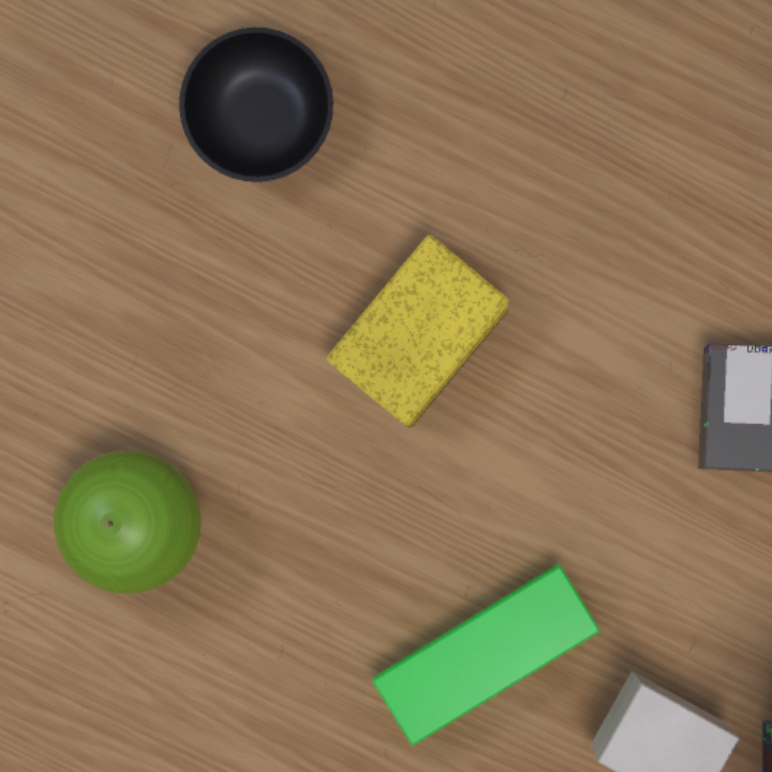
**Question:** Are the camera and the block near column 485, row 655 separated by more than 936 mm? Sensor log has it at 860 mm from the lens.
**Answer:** no

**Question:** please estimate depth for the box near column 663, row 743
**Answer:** The depth is 822 mm.

